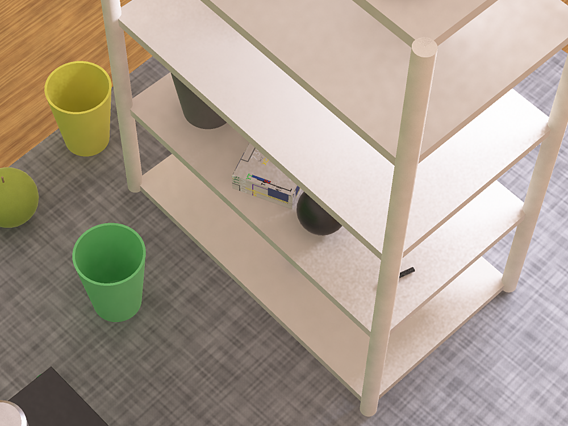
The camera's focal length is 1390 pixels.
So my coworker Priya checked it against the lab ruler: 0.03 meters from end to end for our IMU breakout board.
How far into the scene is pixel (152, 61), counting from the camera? Close to 1.9 meters.
